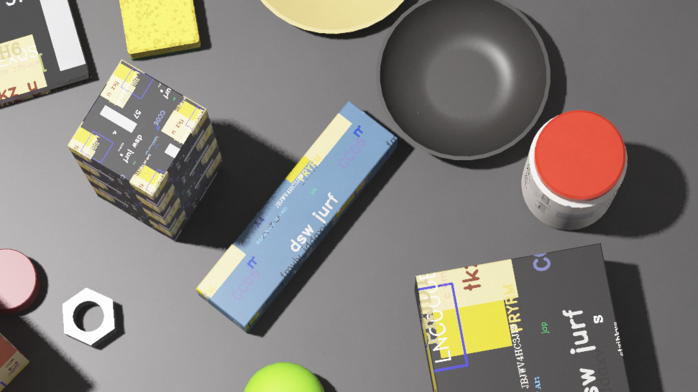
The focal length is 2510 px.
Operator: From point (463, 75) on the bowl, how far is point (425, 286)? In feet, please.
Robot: 0.6 feet
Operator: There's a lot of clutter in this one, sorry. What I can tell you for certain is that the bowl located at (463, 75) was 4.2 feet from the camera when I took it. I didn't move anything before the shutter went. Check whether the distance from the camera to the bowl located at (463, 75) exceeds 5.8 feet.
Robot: No
